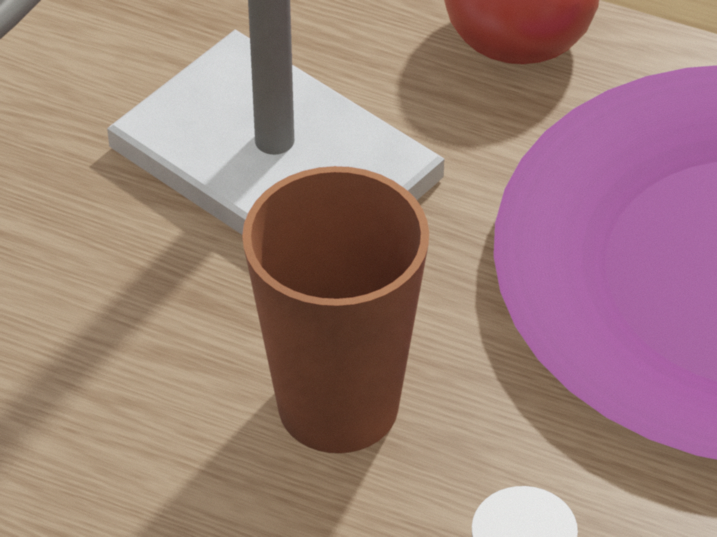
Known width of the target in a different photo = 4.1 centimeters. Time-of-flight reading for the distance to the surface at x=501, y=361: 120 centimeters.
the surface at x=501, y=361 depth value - 120 centimeters
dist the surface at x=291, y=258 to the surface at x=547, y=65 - 25.2 centimeters
